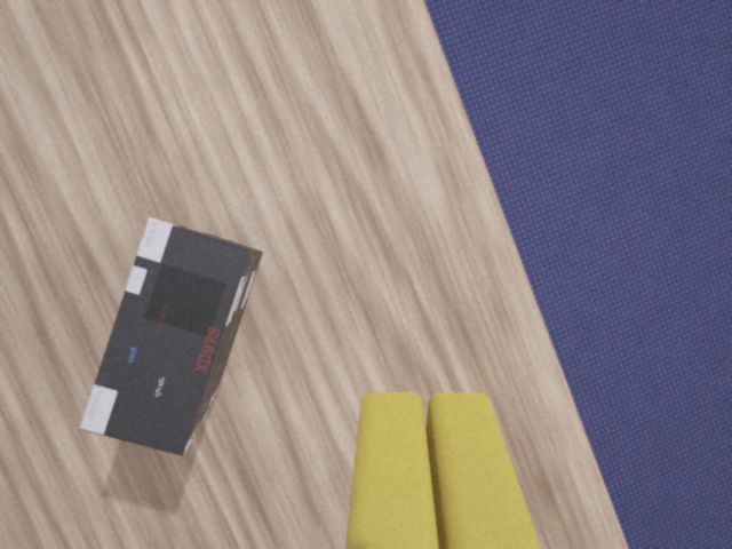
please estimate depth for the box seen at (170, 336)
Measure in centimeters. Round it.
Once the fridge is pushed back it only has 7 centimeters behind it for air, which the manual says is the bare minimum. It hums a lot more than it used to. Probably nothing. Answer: Roughly 17 centimeters.
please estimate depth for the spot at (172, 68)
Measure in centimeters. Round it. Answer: Roughly 25 centimeters.
